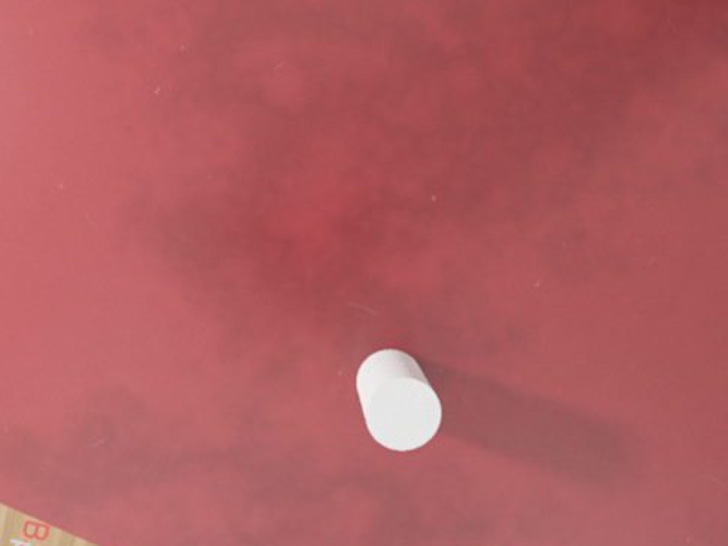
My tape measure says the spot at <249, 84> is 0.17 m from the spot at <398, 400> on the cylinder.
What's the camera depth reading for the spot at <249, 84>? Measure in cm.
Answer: 37.4
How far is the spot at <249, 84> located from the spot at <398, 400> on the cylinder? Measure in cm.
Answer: 17
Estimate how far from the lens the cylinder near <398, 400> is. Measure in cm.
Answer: 34.9
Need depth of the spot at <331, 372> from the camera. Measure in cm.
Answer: 39.9
